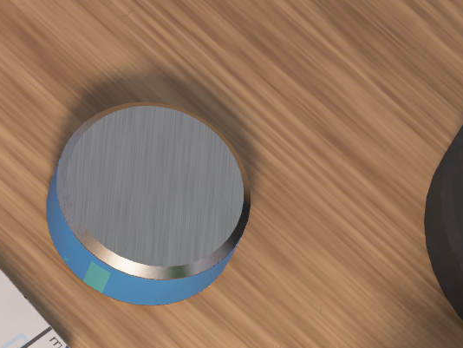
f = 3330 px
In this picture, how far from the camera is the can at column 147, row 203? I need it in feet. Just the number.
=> 4.7
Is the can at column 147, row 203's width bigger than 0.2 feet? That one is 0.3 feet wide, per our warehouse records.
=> Yes.
